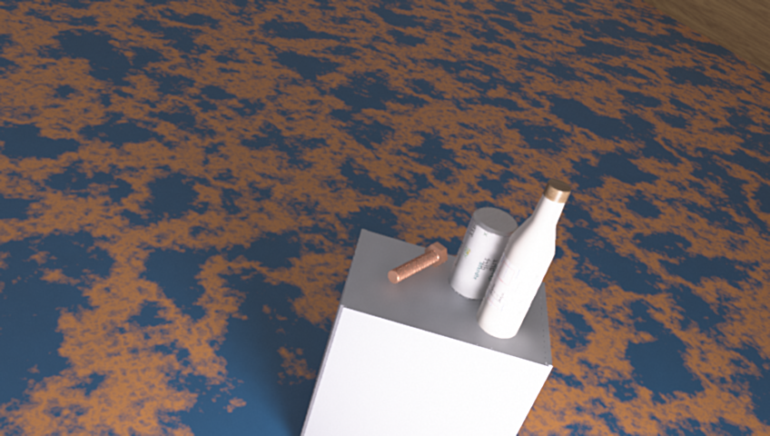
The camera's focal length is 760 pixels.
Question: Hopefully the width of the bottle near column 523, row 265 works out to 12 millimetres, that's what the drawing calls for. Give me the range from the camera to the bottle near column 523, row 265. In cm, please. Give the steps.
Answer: Physical span ≈ 5.7 cm
Endpoints: (506, 248), (547, 267)
Span in pixels = √((547 − 506)² + (267 − 248)²) = 45 px
Depth = focal length × physical span / span in pixels = 760 × 5.7 / 45 = 96.3 cm
